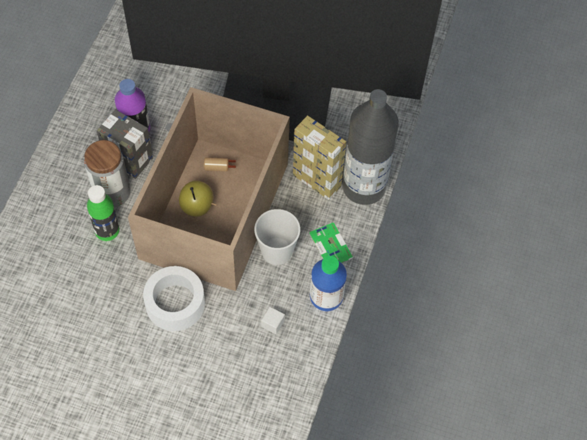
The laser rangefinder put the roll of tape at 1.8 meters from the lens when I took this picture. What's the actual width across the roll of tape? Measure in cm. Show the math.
Distance from the camera = 180.0 cm (given)
Edge pixels: (145, 305), (203, 291)
Size in the image = √((203 − 145)² + (305 − 291)²) = 60 px
Focal length ≈ 1060 px
Actual size = distance from the camera × size in the image ÷ focal length = 180.0 × 60 ÷ 1060 = 10.2 cm
